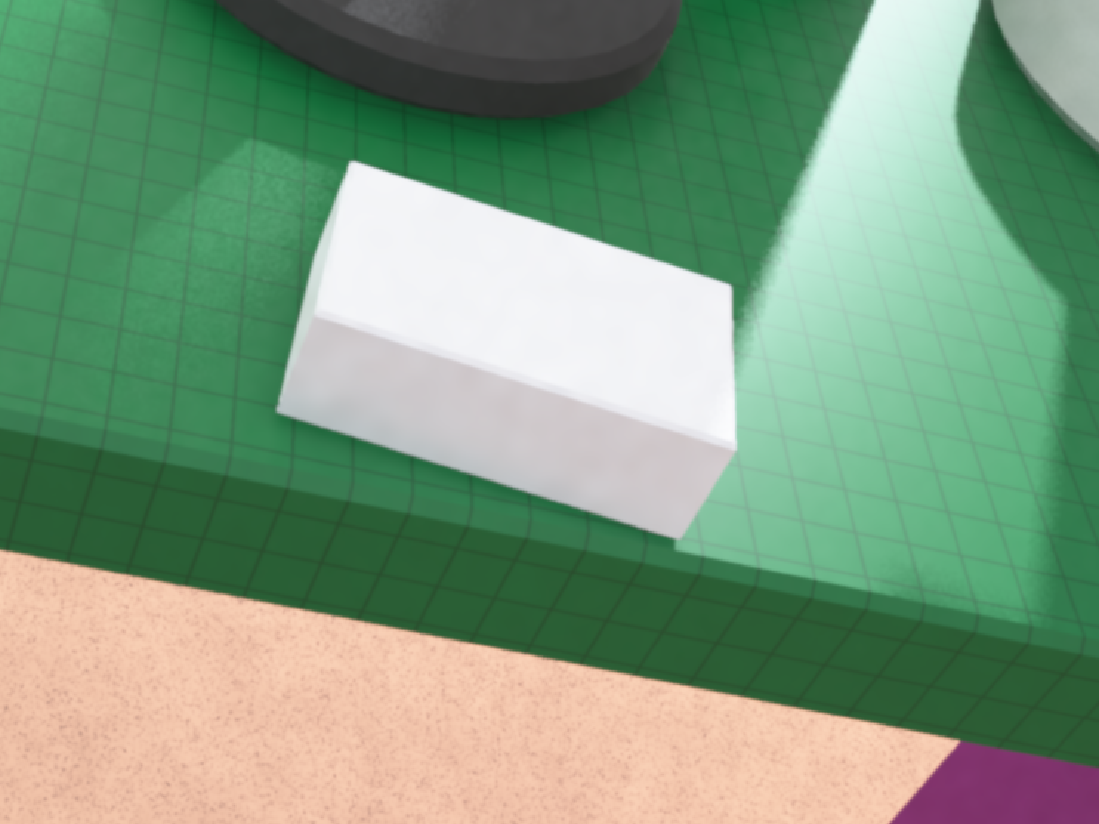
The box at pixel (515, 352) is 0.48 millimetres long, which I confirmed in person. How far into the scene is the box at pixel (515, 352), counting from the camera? about 277 millimetres
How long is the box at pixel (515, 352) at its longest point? Roughly 65 millimetres. The 0.48 millimetres figure must have the wrong number or unit.
